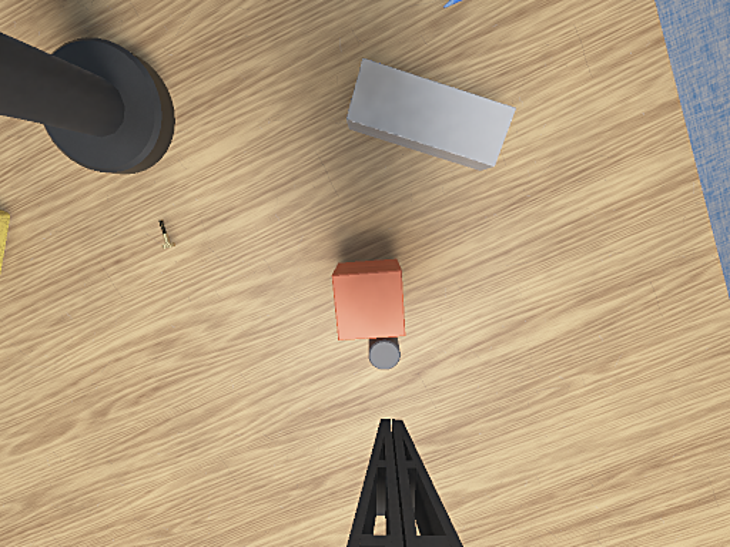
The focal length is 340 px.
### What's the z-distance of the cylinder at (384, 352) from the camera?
26.7 centimeters.

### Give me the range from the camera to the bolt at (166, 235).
27.3 centimeters.

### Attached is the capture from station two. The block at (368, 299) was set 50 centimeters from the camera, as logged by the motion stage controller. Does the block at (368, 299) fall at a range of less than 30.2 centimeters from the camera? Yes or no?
No.

